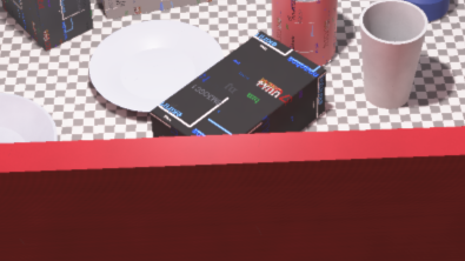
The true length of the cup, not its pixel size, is 12 cm.
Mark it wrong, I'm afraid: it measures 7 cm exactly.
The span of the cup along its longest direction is 7 cm.
